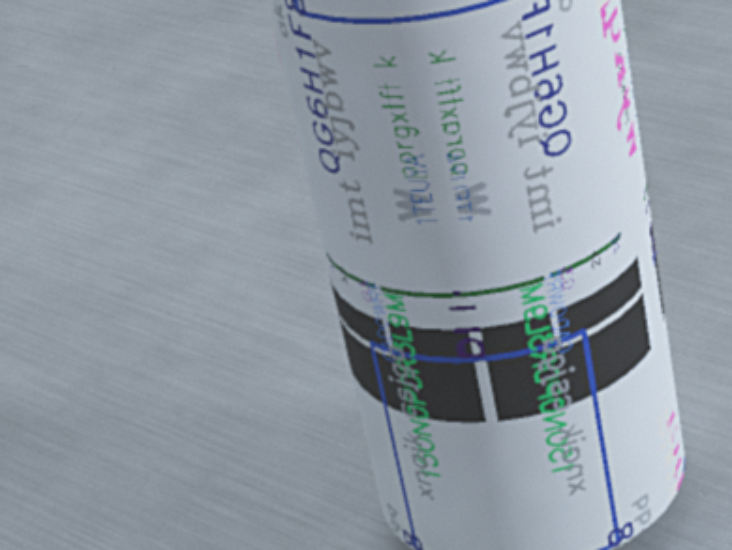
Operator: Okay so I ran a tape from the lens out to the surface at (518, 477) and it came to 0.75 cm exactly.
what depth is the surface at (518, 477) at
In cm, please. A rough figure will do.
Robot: 0.75 cm can't be right. It looks like about 42 cm.
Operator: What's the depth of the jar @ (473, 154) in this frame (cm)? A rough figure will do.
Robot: around 38 cm
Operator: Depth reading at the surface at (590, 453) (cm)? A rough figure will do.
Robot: around 42 cm
